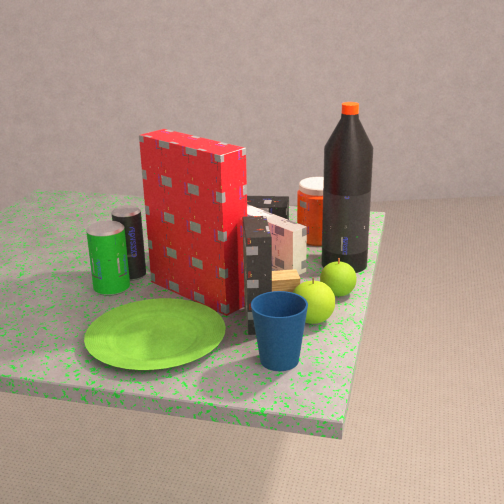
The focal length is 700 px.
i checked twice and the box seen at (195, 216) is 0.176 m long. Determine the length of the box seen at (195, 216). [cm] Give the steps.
Real size = 17.6 cm (from the question)
Answer: 17.6 cm
